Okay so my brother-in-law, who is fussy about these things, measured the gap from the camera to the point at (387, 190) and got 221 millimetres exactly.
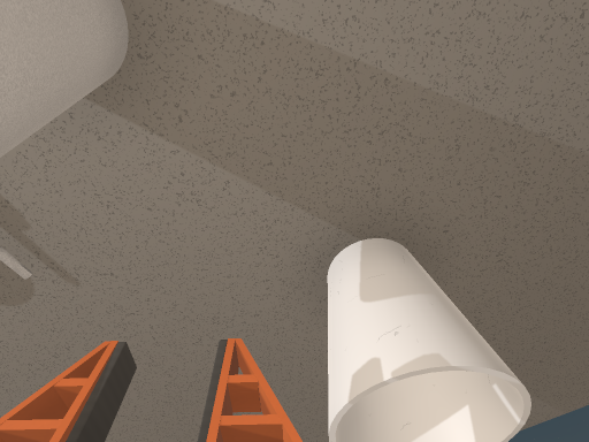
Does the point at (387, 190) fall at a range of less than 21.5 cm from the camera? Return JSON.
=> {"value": false}
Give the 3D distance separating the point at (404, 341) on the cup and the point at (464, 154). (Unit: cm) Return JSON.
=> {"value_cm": 12.8}
